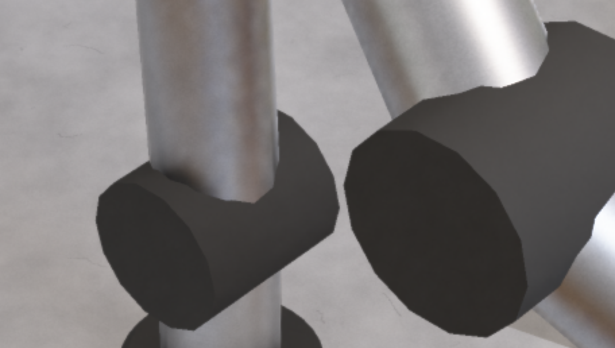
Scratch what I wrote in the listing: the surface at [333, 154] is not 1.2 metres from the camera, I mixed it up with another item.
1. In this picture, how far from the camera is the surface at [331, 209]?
~0.865 metres
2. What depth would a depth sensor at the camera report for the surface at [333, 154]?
~1.071 metres
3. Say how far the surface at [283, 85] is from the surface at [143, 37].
~0.314 metres
